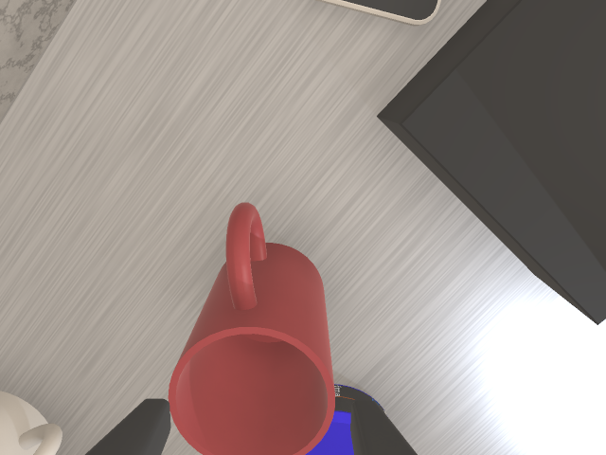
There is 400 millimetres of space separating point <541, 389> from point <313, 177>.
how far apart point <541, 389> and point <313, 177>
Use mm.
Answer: 400 millimetres
